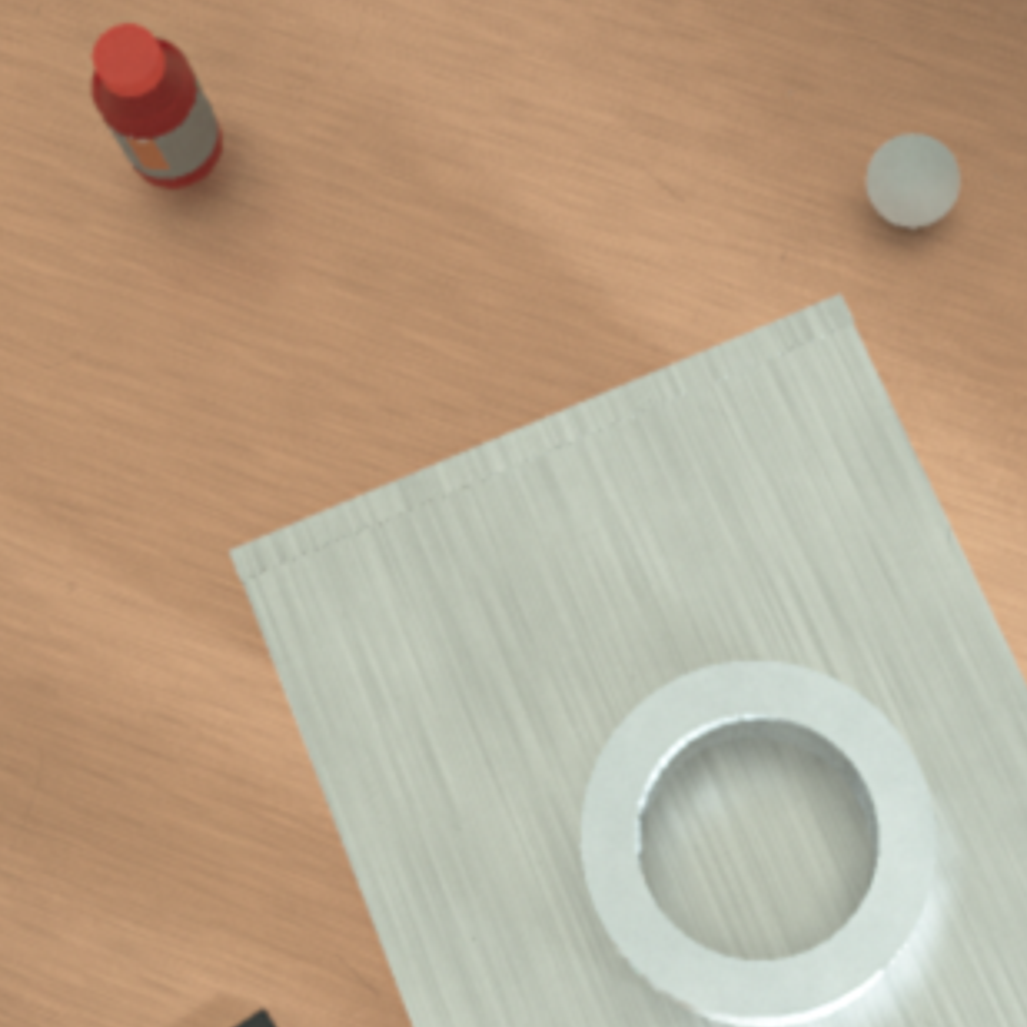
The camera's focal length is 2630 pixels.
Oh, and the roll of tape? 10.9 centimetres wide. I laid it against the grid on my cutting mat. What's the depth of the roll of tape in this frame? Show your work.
Physical span = 10.9 cm (as stated)
Edge pixels: (630, 715), (882, 966)
Span in pixels = sqrt((882 - 630)^2 + (966 - 715)^2) = 356 px
Distance = focal length * physical span / span in pixels = 2630 * 10.9 / 356 = 80.5 cm
